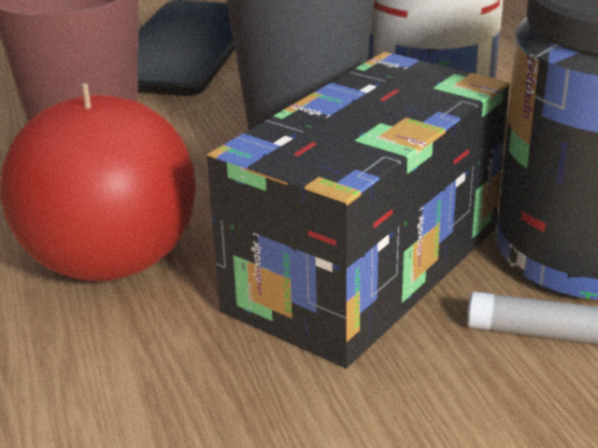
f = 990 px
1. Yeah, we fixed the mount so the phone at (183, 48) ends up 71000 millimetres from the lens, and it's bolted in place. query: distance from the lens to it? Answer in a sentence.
That 71000 millimetres doesn't fit this picture. I'd estimate 651 millimetres.
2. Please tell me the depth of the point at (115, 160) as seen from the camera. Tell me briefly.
Estimated at 392 millimetres.
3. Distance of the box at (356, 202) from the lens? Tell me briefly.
346 millimetres or so.
